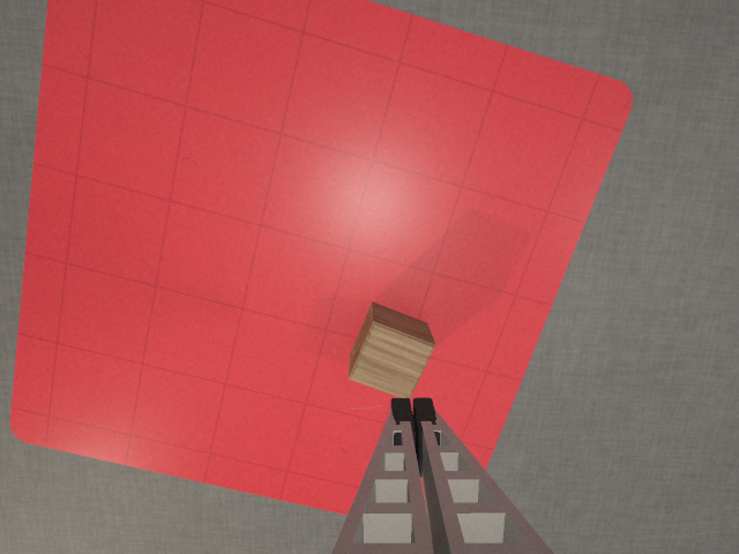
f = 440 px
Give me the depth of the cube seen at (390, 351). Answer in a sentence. It's roughly 21.8 cm from the lens.
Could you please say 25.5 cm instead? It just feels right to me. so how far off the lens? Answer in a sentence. I'd say 21.8 cm.
